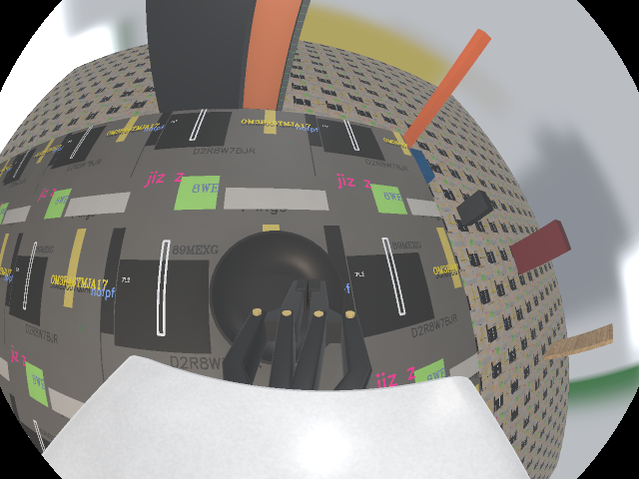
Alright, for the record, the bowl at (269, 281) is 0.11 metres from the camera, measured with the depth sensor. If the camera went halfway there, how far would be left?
That comes to 0.055 metres.
